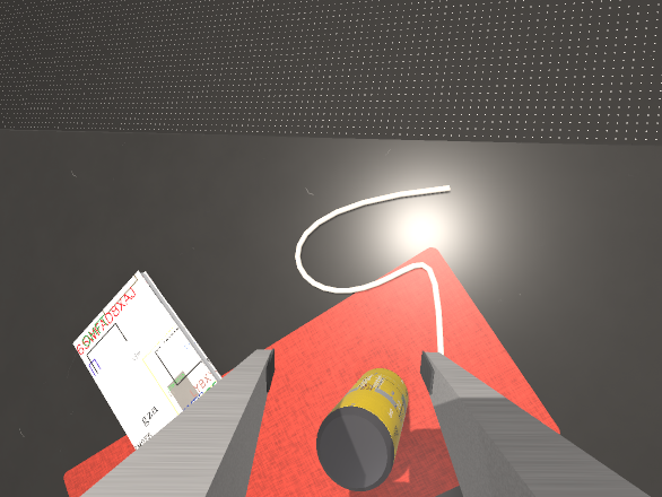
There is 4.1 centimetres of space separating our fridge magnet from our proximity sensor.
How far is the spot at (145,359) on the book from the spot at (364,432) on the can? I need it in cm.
32.1
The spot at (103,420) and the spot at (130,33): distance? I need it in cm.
178.5
